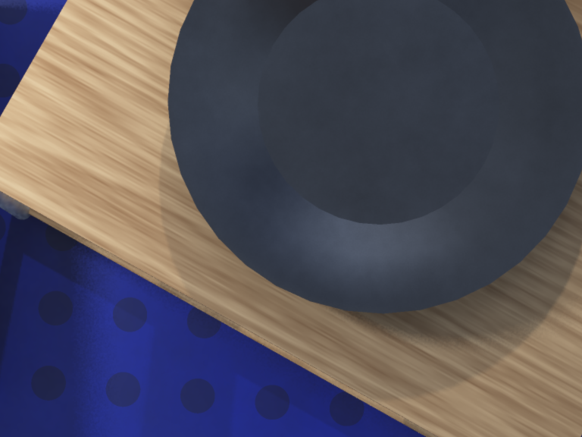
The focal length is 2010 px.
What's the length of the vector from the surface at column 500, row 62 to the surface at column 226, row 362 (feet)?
1.3 ft
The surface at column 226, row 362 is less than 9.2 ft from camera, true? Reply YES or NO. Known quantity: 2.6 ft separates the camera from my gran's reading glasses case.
YES
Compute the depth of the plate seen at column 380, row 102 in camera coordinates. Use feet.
4 ft
